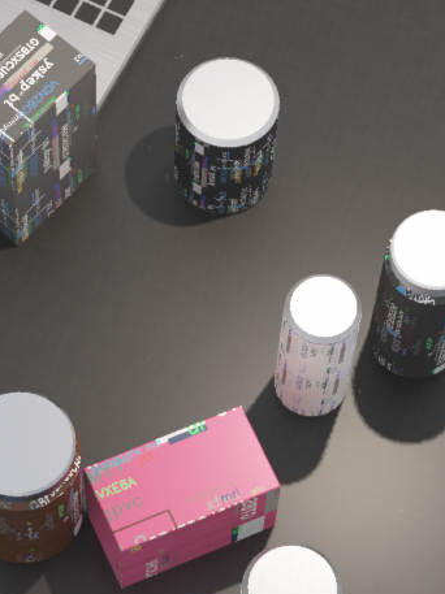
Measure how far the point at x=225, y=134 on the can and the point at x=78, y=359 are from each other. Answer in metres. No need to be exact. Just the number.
0.2
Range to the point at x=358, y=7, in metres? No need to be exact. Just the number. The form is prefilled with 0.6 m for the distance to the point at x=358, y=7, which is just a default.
2
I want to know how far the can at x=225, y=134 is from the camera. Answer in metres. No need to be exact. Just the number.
1.8
